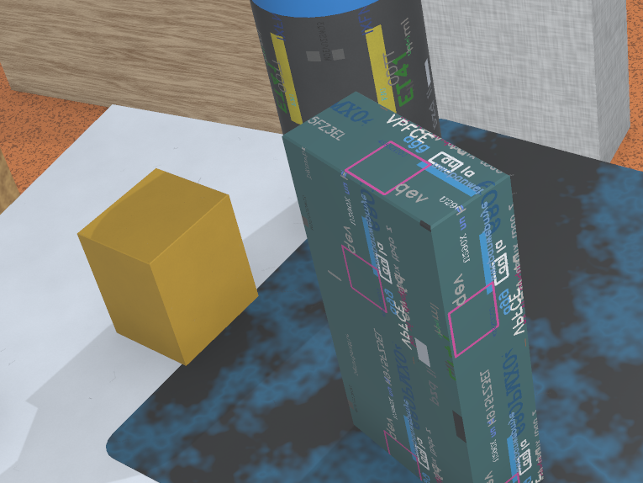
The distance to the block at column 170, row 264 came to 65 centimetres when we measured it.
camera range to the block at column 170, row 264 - 65 centimetres
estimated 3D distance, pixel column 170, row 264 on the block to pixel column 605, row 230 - 24 centimetres
